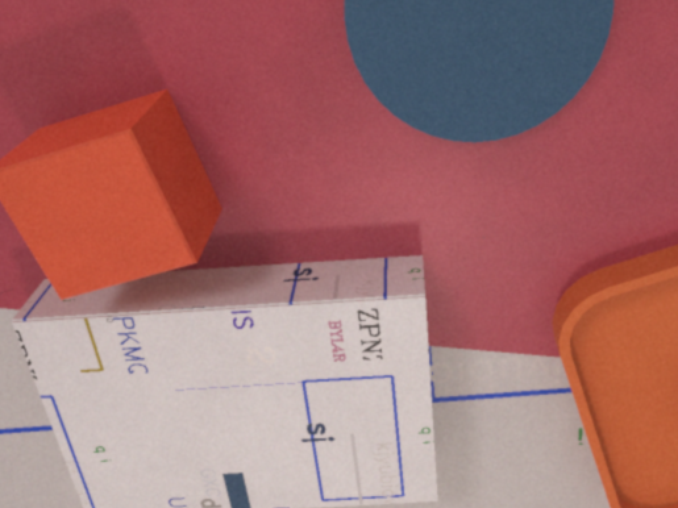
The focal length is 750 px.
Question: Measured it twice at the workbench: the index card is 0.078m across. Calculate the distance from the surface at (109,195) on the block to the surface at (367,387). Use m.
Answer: Approximately 0.138m

